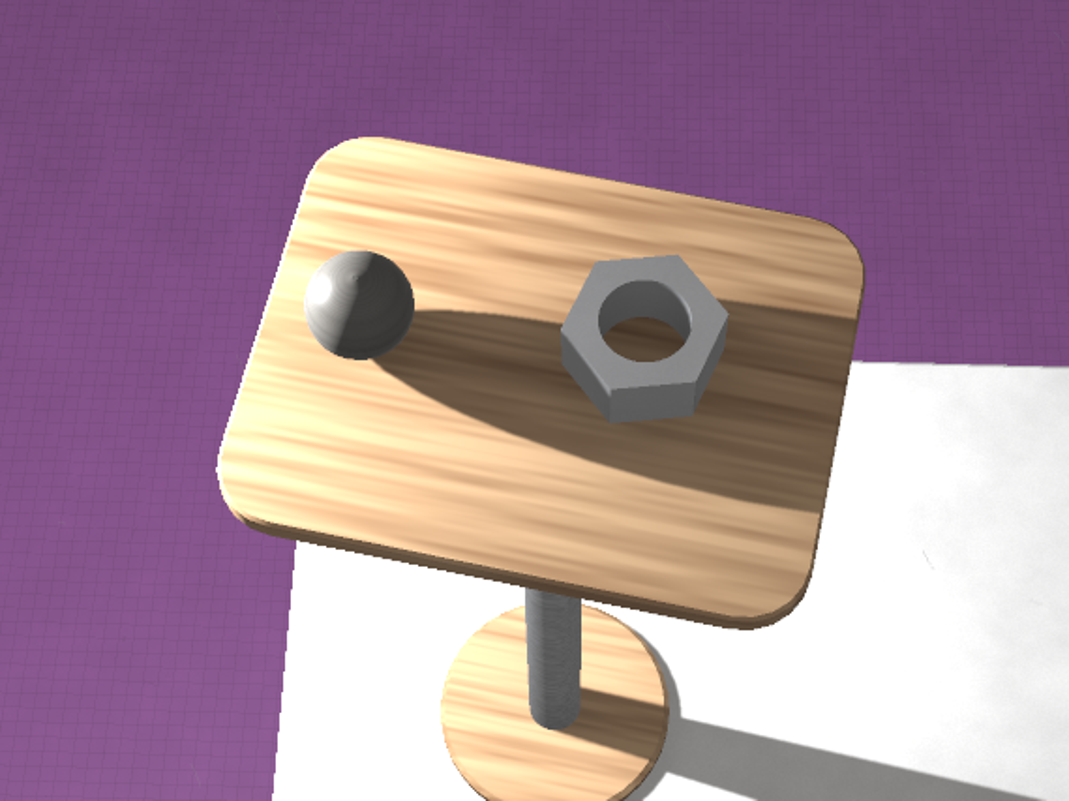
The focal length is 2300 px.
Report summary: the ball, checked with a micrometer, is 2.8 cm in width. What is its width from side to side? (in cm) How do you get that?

True size: about 2.8 cm, as given
Answer: 2.8 cm
